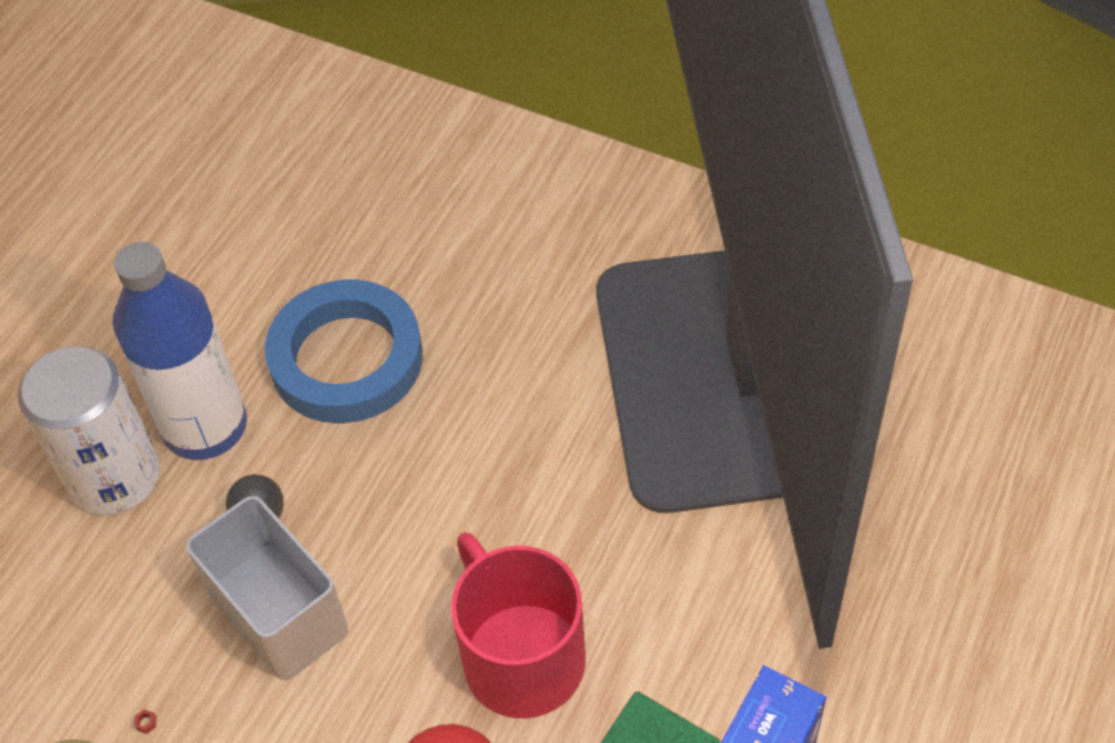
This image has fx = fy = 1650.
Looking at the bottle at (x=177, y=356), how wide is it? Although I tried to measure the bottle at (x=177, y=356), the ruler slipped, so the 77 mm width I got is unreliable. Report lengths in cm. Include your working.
Distance from the camera ≈ 110.5 cm
Opposite edges: (130, 369), (216, 331)
Size in the image = √((216 - 130)² + (369 - 331)²) = 94 px
Real size = distance from the camera · size in the image / focal length = 110.5 · 94 / 1650 = 6.3 cm
